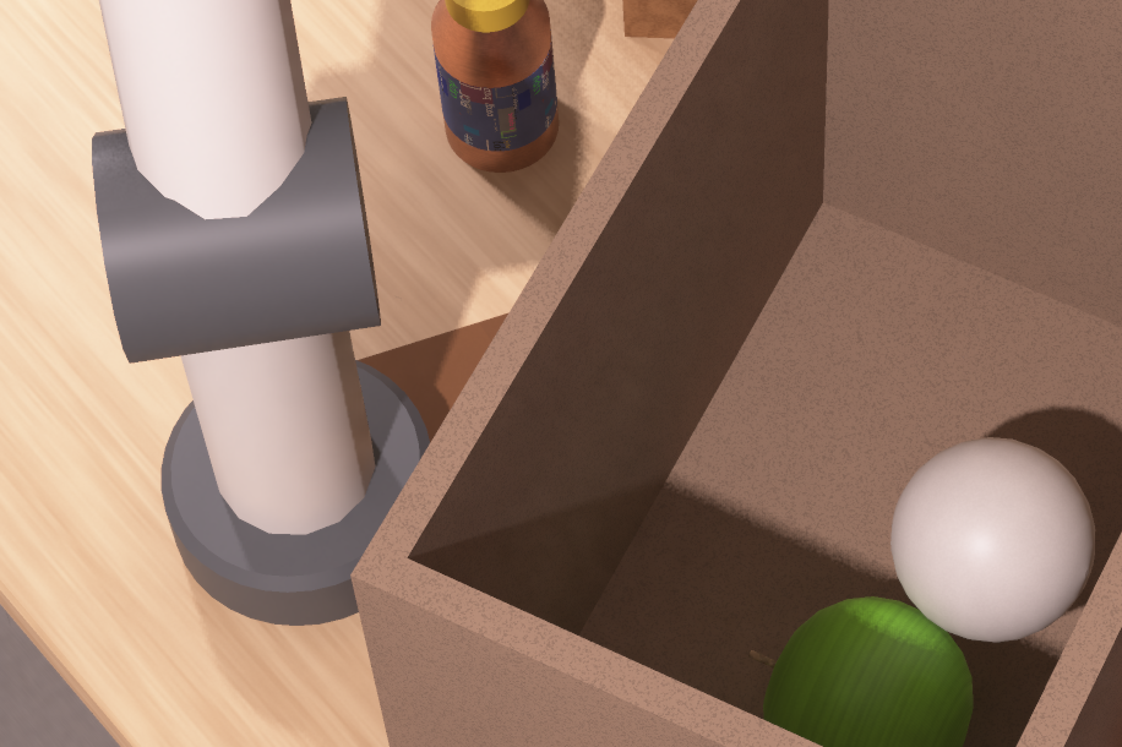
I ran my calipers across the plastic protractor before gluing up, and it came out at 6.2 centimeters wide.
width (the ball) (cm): 6.5
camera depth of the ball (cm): 115.6
